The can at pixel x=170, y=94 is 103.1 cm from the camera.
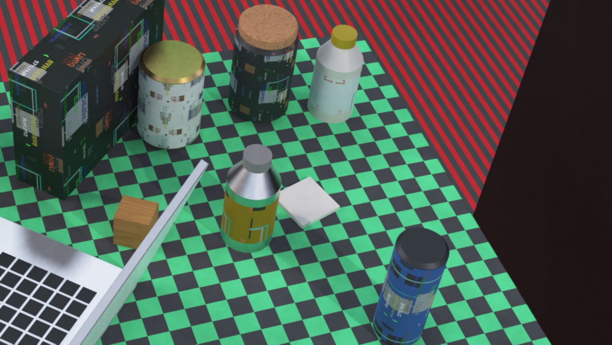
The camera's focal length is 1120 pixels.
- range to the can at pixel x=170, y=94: 103.1 cm.
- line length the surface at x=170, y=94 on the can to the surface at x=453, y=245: 29.9 cm.
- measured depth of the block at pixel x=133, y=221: 96.9 cm.
